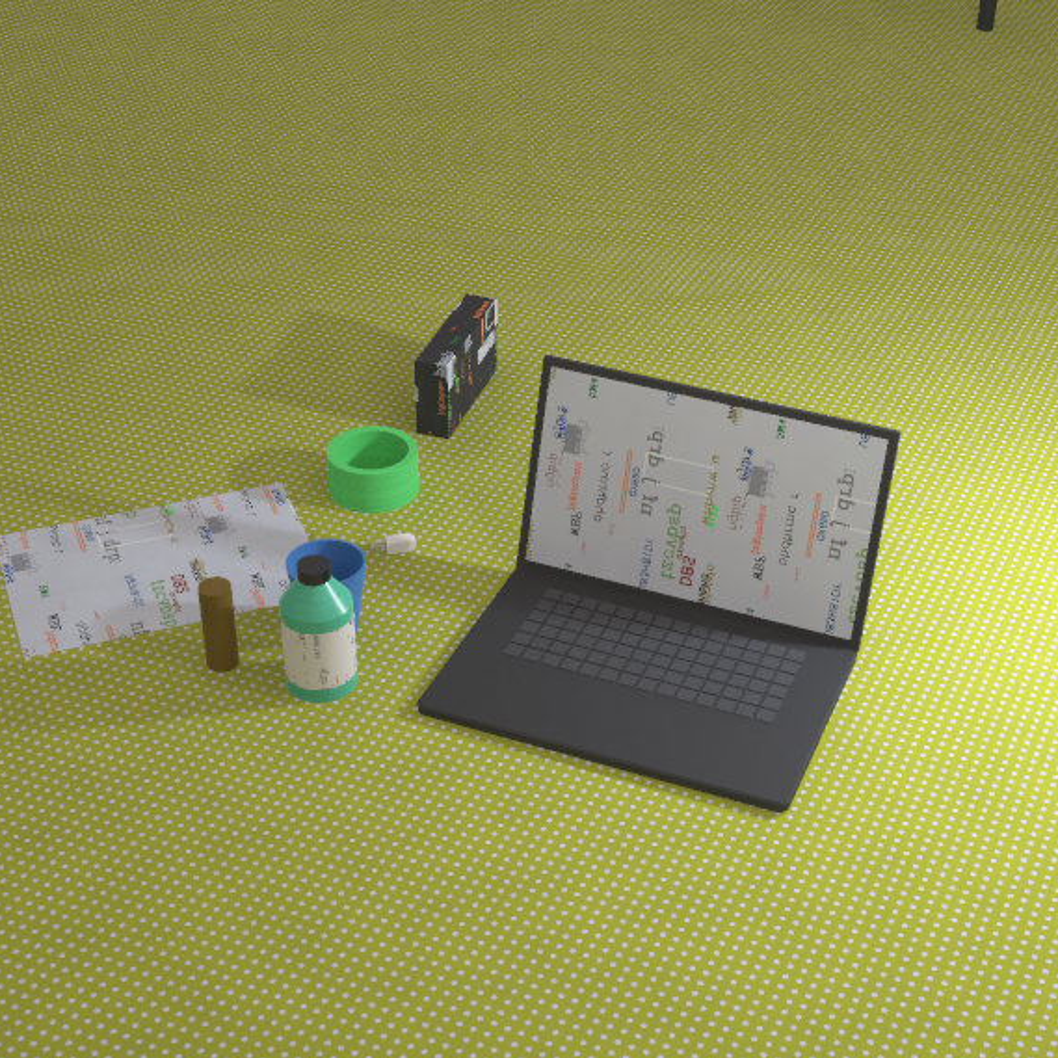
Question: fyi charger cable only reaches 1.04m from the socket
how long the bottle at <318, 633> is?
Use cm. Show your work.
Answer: Distance from the camera ≈ 174.6 cm
Endpoints: (312, 554), (324, 701)
Span in pixels = sqrt((324 - 312)^2 + (701 - 554)^2) = 147 px
Focal length ≈ 1950 px
Physical span = distance from the camera * span in pixels / focal length = 174.6 * 147 / 1950 = 13.2 cm
